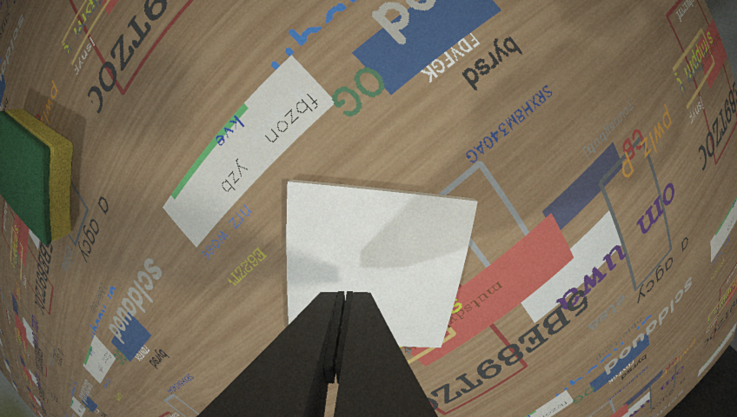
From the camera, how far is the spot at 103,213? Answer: 115 mm
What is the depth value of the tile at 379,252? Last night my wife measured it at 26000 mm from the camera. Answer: About 110 mm, going by the photo. Is 26000 mm a typo?
